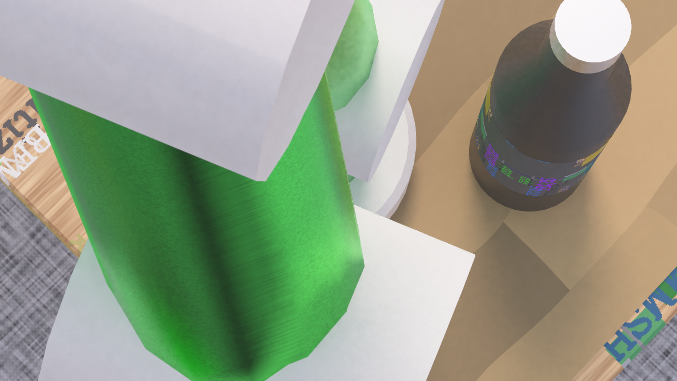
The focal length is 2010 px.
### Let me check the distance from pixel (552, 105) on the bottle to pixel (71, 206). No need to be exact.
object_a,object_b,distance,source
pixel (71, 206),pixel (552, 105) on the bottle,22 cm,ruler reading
According to the information above, 22 cm.

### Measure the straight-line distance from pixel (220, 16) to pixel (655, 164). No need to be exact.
I get 53 cm.

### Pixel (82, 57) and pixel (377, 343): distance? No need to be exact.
Straight line: 11 cm.

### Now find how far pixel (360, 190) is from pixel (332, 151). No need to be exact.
It comes to 40 cm.

